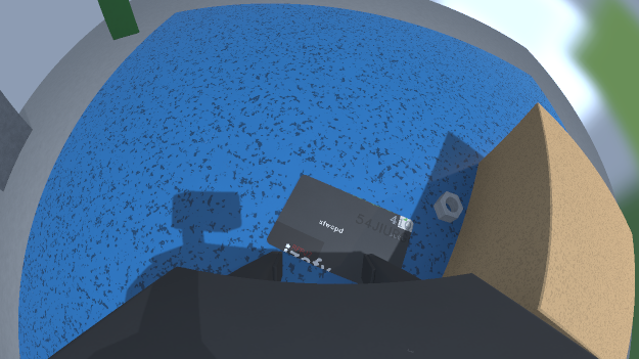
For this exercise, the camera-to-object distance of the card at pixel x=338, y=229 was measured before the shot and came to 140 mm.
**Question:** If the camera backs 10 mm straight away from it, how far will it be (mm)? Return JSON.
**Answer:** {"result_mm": 150}

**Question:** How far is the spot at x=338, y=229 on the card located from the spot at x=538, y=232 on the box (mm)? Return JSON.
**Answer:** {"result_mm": 111}

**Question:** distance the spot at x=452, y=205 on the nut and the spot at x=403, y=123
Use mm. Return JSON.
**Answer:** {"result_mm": 83}

